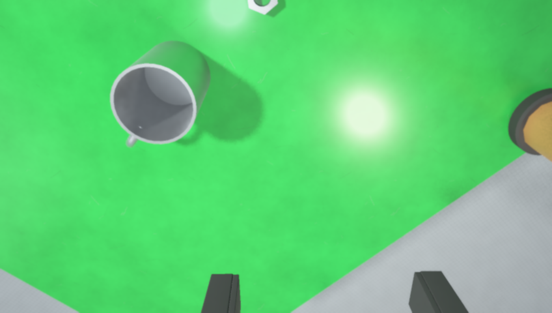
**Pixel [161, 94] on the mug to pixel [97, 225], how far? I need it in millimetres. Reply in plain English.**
From pixel [161, 94] on the mug to pixel [97, 225] it is 240 mm.

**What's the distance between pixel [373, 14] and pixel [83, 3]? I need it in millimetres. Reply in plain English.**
A straight line from pixel [373, 14] to pixel [83, 3] would be 332 mm long.

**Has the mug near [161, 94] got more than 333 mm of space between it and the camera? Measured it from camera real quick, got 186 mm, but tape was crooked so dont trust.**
Yes

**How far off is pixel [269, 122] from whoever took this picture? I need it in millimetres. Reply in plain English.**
Along the camera's viewing axis, pixel [269, 122] is 501 mm out.

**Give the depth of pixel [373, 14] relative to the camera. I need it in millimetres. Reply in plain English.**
Seen from the camera, pixel [373, 14] lies at a depth of 441 mm.

